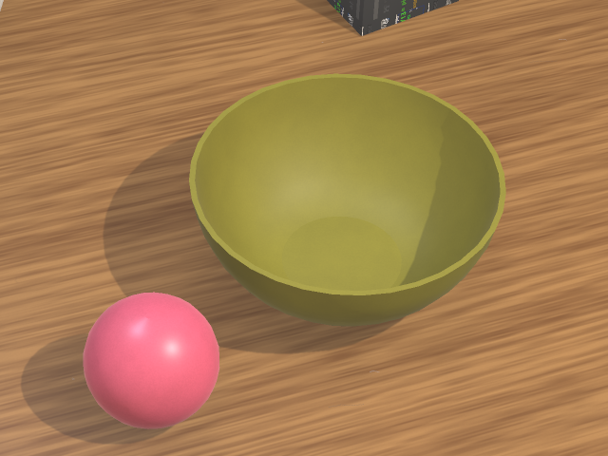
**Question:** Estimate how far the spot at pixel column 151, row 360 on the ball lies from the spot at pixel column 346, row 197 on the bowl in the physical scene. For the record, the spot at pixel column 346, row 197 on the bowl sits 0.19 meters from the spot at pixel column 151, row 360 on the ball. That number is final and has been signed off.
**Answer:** 0.19 meters

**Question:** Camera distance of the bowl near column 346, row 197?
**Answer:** 0.85 meters

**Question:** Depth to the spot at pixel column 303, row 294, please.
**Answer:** 0.729 meters

